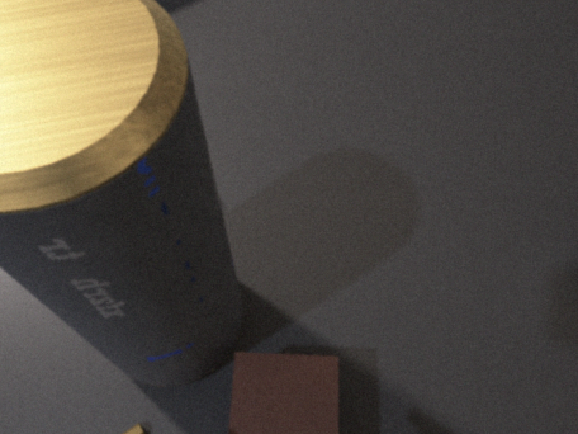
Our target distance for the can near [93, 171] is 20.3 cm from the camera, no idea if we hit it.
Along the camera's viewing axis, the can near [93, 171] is 8.2 cm out.
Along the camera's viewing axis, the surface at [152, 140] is 8.6 cm out.
